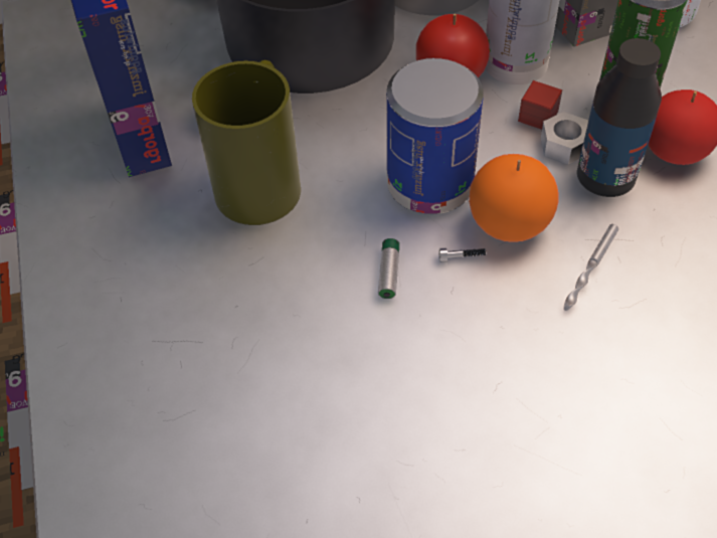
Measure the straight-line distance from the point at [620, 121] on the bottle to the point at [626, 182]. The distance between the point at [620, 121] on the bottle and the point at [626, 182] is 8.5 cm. Using the given value, 8.5 cm.
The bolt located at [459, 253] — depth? 85.9 cm from the camera.
